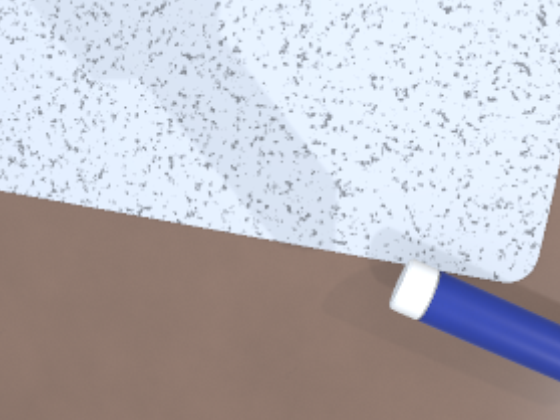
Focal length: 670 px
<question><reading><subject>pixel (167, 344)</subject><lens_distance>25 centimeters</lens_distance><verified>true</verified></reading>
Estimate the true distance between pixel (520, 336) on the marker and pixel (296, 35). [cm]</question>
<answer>The Euclidean distance from pixel (520, 336) on the marker to pixel (296, 35) measures 12.3 centimeters.</answer>
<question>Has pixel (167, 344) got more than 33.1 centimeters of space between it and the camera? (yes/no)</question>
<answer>No</answer>
